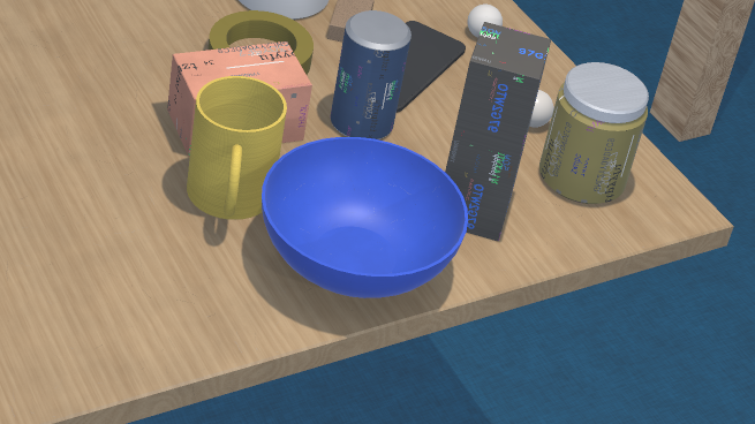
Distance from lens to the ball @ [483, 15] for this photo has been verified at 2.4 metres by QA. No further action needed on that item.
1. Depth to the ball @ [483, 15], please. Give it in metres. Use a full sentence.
The ball @ [483, 15] sits 2.4 metres from the camera.
